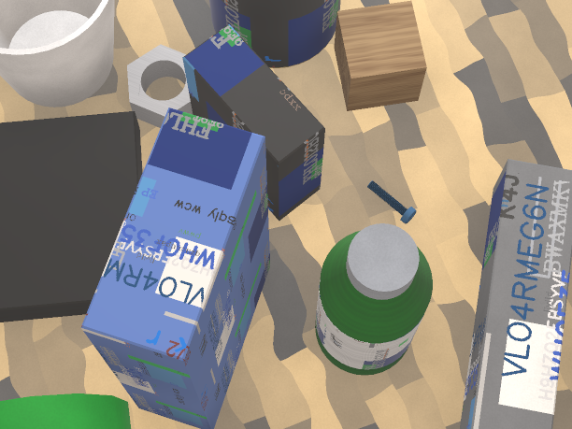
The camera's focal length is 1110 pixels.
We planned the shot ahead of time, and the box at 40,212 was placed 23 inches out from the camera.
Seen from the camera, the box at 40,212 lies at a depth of 23 inches.
